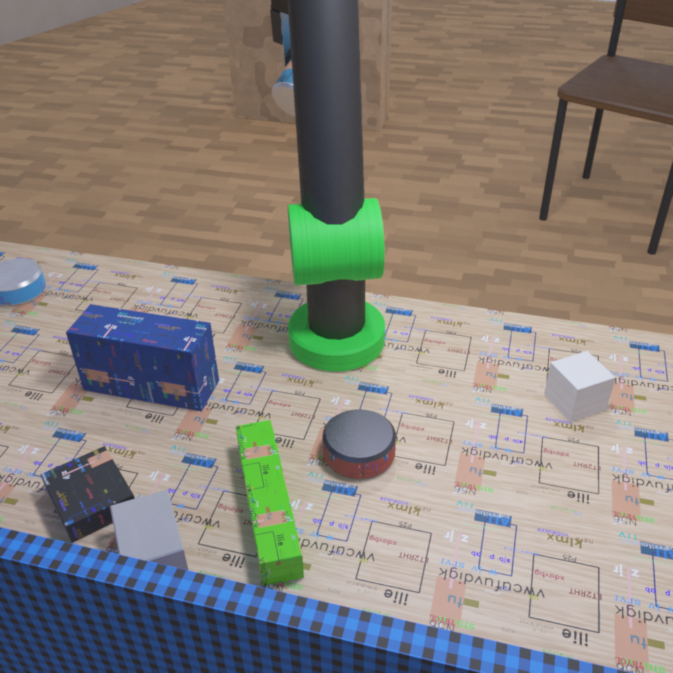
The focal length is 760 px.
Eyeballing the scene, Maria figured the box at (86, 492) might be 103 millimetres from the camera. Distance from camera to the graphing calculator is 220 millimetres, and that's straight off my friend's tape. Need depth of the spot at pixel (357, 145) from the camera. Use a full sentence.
The distance from the camera to the spot at pixel (357, 145) is 887 millimetres.

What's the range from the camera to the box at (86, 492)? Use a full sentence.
The distance from the camera to the box at (86, 492) is 818 millimetres.

